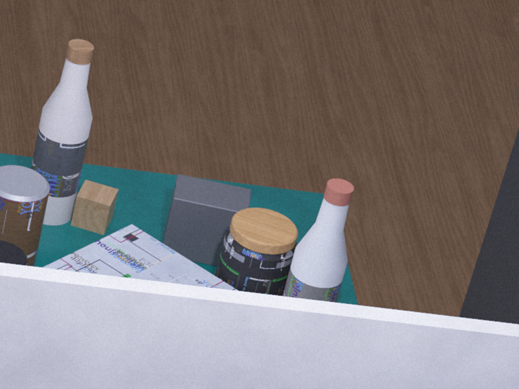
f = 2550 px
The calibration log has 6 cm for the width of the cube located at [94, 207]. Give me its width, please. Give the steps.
Actual span = 6.0 cm (given)
Answer: 6.0 cm
